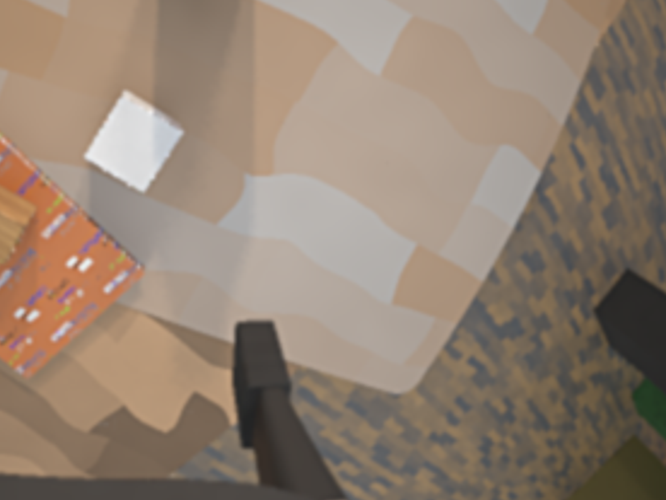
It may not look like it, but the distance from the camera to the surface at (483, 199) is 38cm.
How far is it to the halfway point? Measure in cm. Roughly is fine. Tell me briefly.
That comes to 19cm.
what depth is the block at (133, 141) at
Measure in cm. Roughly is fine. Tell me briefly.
That's 25cm.
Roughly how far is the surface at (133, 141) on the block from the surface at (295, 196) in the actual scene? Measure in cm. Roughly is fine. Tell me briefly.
Straight line: 11cm.
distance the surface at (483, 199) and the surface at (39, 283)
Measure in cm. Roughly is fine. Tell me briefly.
31cm
